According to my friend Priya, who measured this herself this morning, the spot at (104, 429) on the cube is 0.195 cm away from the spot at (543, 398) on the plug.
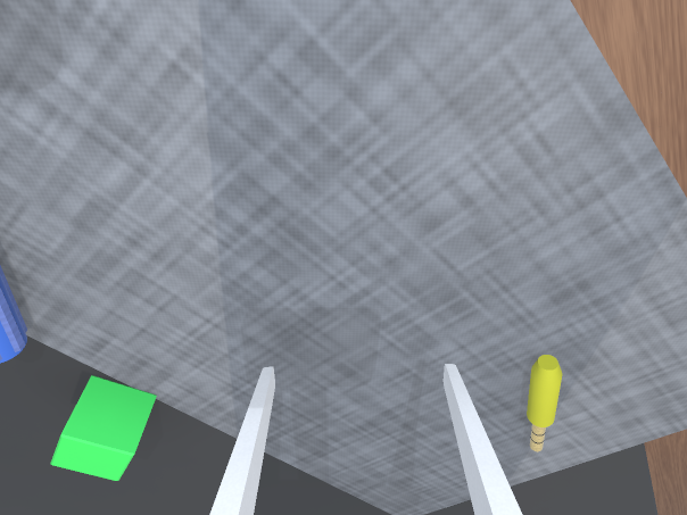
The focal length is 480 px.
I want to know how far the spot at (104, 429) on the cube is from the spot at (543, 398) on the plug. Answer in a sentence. About 0.195 m, going by the photo. Is 0.195 cm a typo?
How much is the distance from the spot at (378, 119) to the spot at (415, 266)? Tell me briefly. 0.06 m
